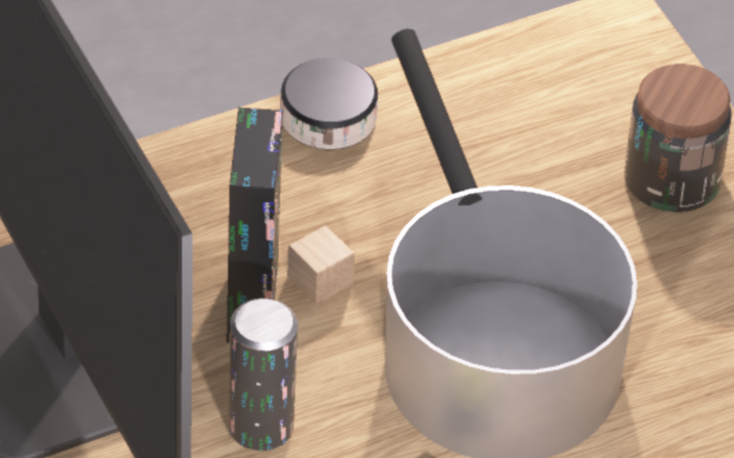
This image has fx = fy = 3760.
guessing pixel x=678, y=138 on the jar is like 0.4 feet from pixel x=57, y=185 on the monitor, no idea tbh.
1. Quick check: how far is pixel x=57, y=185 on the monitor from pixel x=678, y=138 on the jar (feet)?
1.9 feet
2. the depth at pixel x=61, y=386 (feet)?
10 feet
